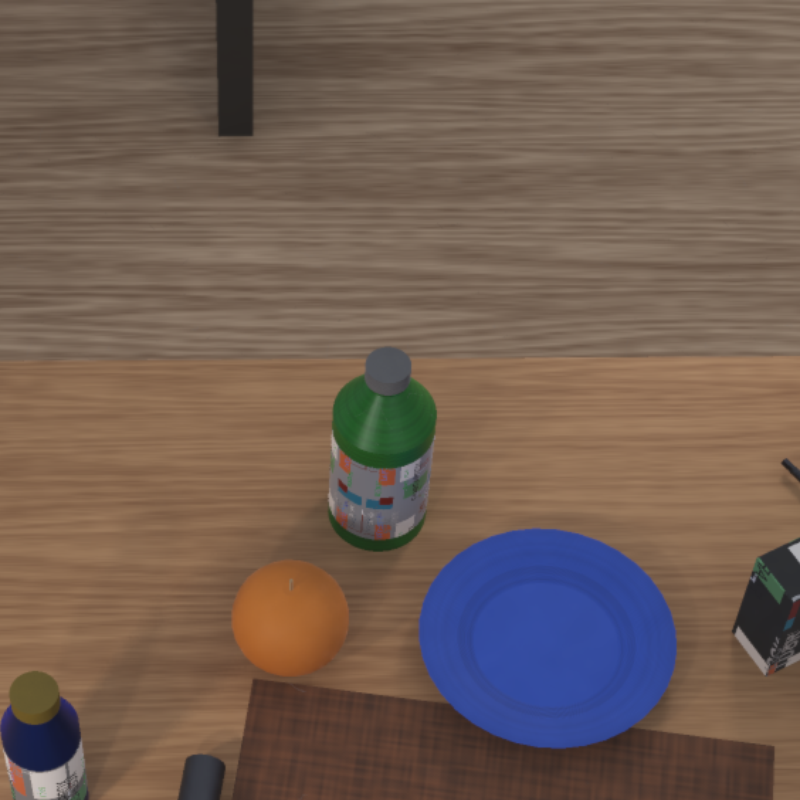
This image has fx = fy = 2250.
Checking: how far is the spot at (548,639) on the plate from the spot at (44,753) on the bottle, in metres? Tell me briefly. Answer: It comes to 0.37 meters.
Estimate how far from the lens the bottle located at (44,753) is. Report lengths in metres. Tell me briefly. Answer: About 1.38 meters from the camera.
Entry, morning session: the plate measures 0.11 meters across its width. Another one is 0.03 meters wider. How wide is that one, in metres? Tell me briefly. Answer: Going by the figure you gave, it's 0.14 meters.
